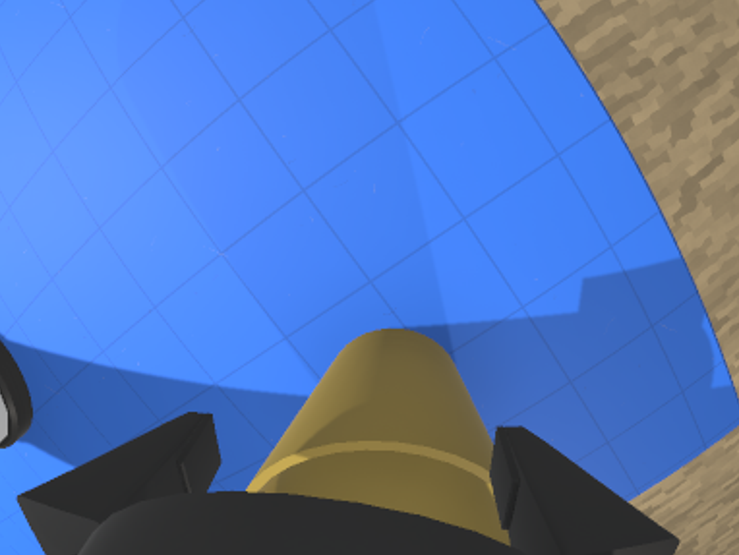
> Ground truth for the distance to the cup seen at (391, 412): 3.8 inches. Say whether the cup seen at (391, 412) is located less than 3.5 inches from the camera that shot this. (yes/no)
no
